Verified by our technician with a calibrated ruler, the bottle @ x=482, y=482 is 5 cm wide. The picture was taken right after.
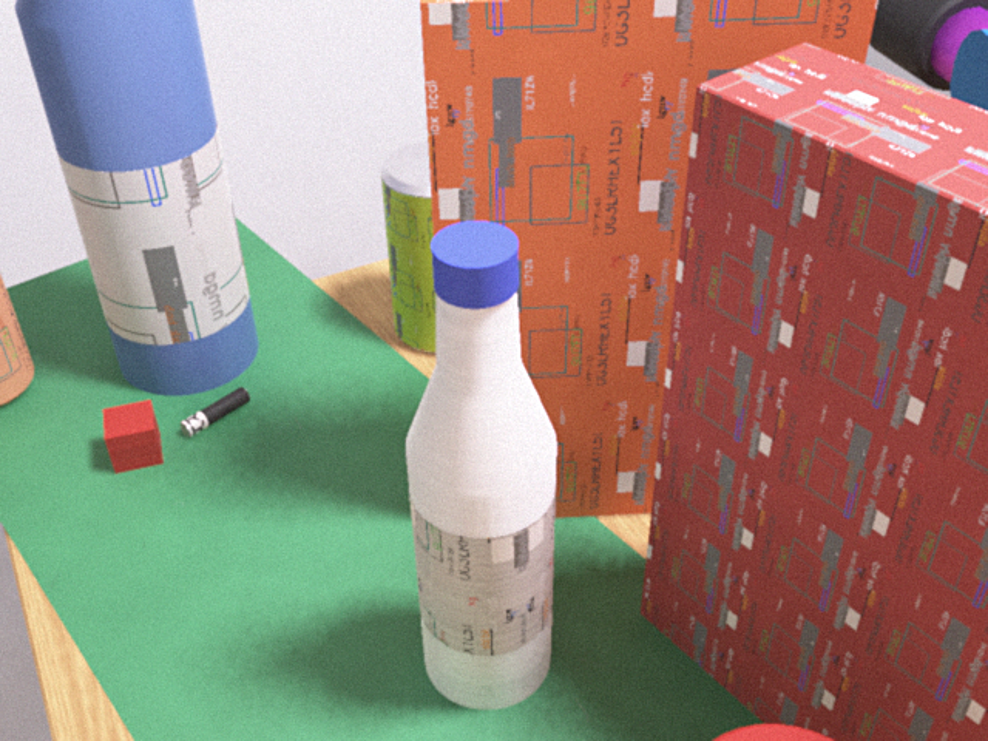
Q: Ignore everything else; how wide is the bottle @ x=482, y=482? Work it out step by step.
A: Actual span = 5.0 cm, as given
Answer: 5.0 cm
